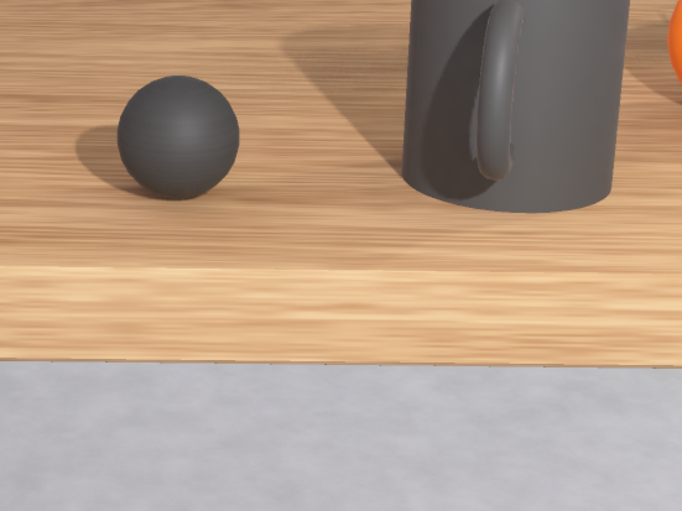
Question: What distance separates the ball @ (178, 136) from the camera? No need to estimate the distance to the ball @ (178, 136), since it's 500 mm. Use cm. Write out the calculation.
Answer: Distance = 50.0 cm (from the question)
So the depth is 50.0 cm.
